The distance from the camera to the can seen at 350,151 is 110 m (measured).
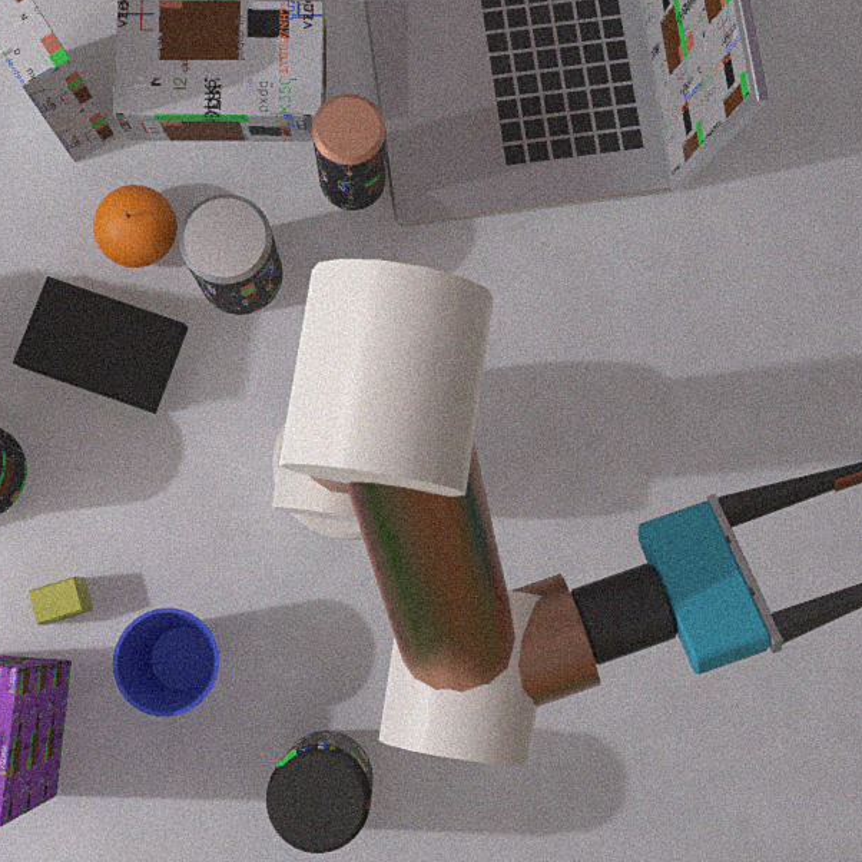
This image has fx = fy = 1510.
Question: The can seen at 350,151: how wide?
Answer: 5.1 cm

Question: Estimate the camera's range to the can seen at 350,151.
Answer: About 107.6 cm, going by the photo. Is 110 m a typo?

